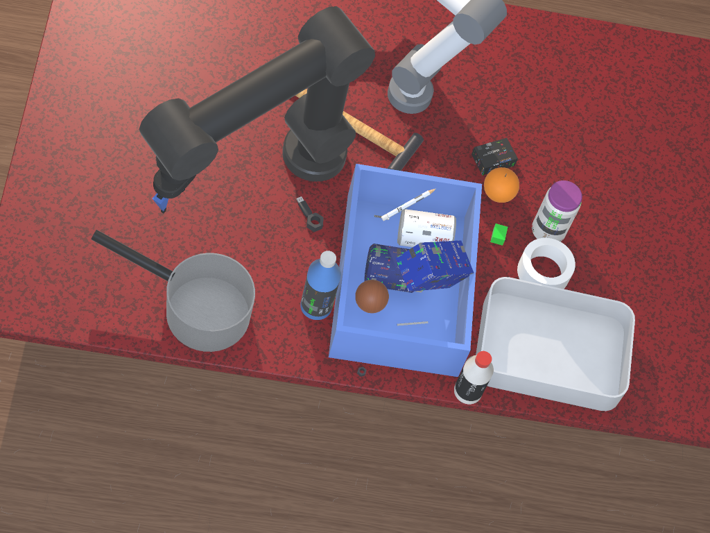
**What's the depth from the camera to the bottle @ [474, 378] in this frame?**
About 3 meters

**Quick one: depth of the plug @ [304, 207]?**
About 3.2 meters

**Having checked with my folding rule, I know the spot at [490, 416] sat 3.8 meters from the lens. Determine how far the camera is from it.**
3.8 meters

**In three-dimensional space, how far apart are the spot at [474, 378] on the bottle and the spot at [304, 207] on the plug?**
About 0.5 meters

